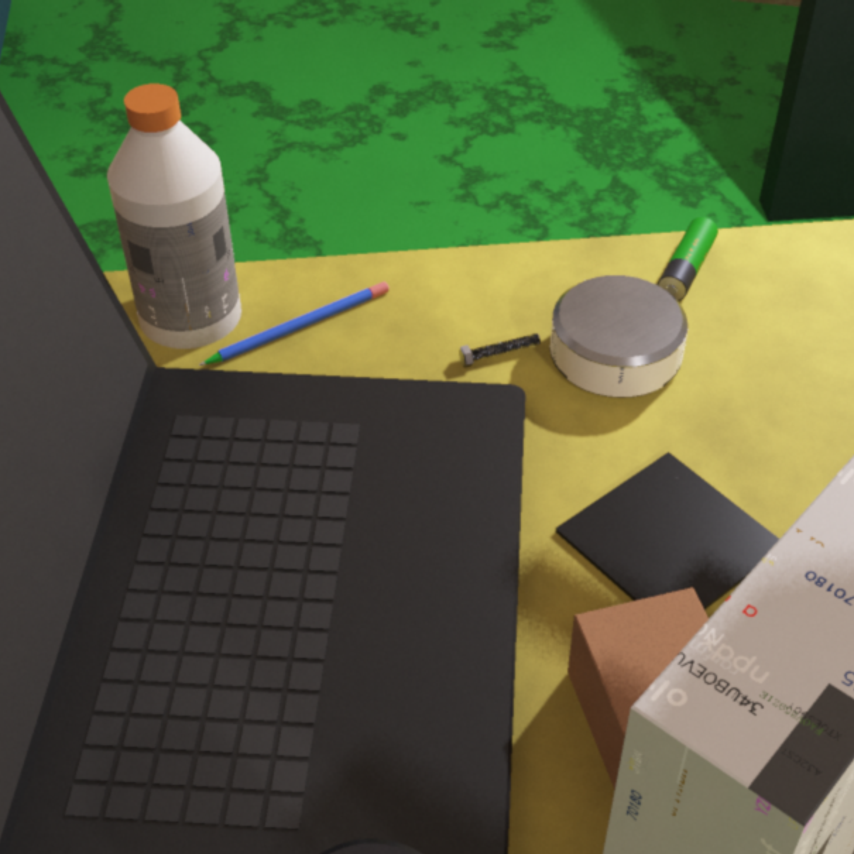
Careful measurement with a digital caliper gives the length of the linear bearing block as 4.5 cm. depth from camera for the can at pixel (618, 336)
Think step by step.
Physical size ≈ 8.2 cm
Opposite edges: (551, 336), (685, 336)
Size in the image = 685 - 551 = 134 px
Focal length ≈ 1360 px
Depth = focal length × physical size / size in the image = 1360 × 8.2 / 134 = 83.2 cm
